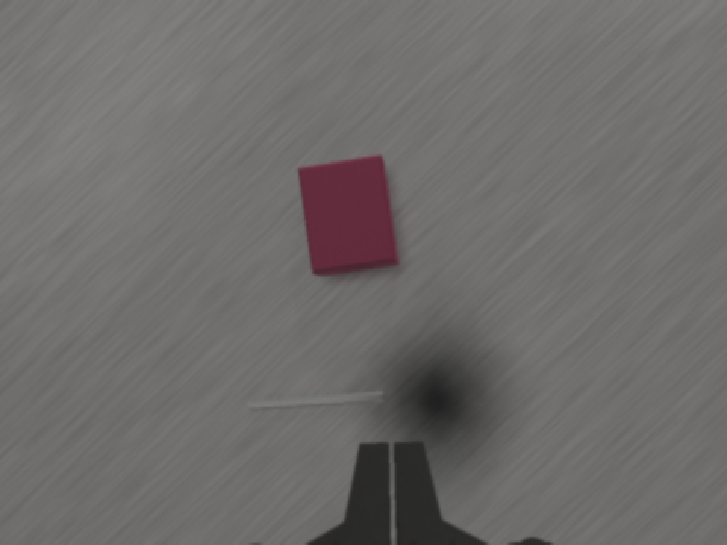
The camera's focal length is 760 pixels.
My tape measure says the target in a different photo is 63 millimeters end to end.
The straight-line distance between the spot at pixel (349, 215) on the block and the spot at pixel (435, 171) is 50 millimeters.
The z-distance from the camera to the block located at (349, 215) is 320 millimeters.
